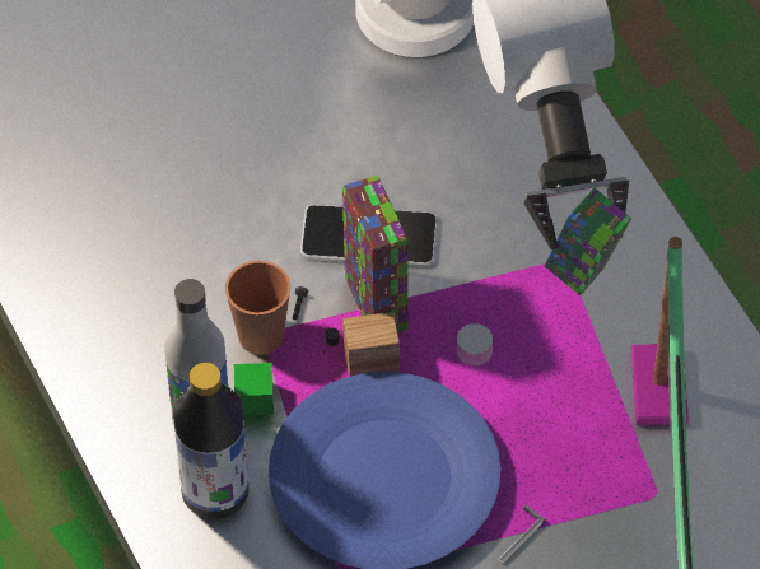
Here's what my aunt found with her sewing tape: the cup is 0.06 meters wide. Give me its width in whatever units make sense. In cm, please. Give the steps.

True size ≈ 6.0 cm (your figure)
Answer: 6.0 cm
